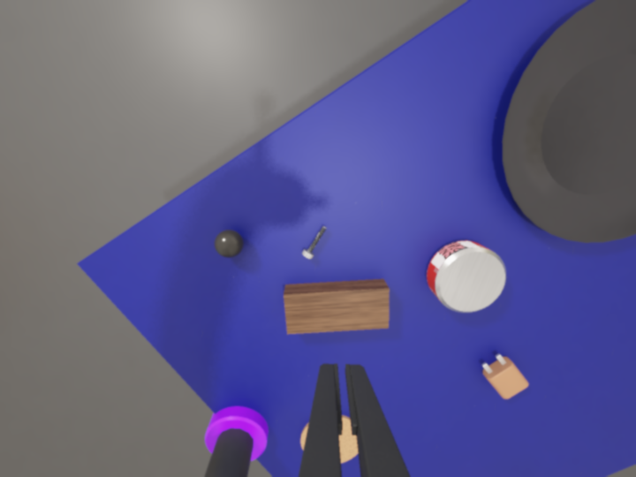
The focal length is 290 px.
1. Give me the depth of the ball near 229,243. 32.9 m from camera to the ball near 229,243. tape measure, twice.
That 32.9 m doesn't fit this picture. I'd estimate 32.9 cm.
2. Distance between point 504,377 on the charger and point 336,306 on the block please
approximately 26.1 cm
